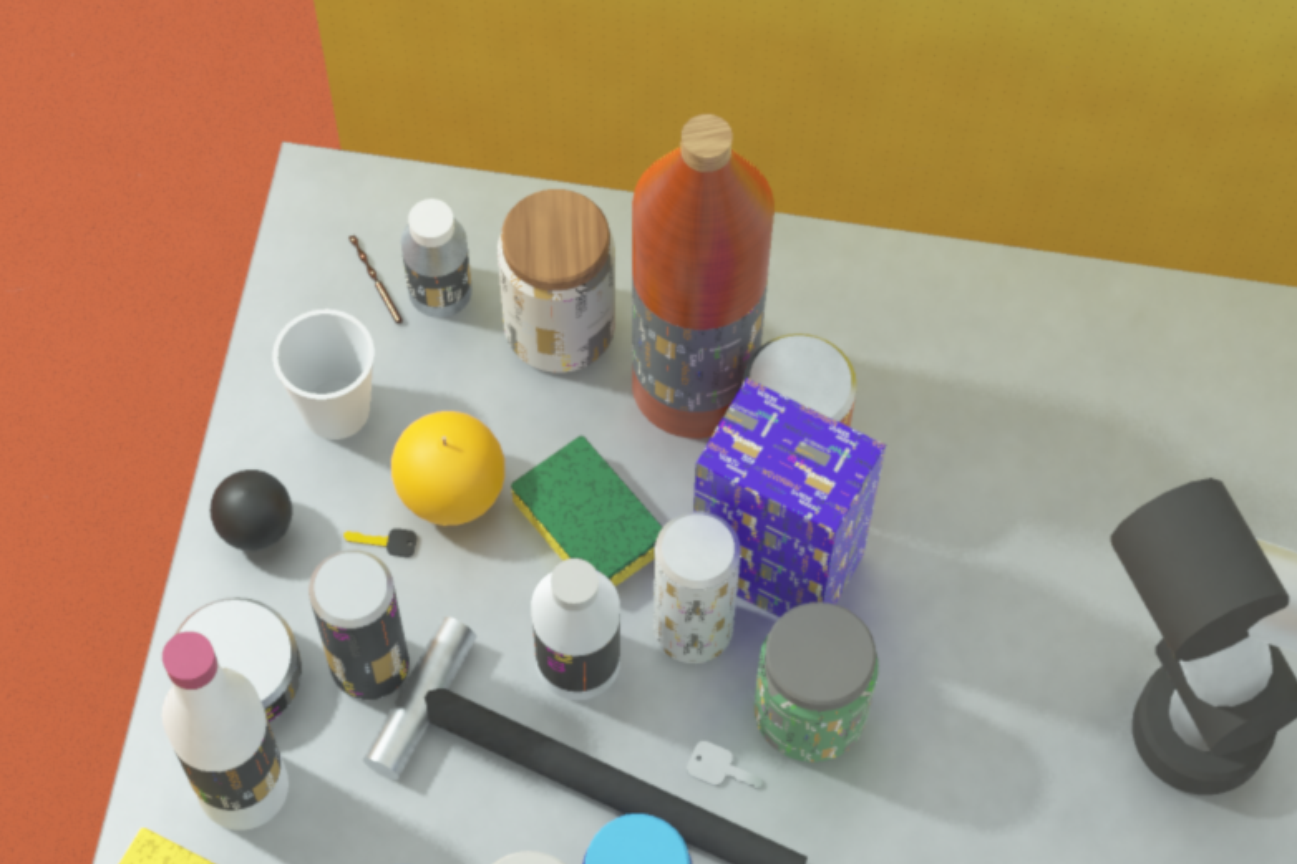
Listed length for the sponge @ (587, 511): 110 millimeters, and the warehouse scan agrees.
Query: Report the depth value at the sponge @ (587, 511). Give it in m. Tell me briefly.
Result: 1.92 m from the camera.
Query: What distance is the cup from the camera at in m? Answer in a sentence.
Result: That's 1.98 m.
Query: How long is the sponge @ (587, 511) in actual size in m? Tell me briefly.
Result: According to the information above, 0.11 m.
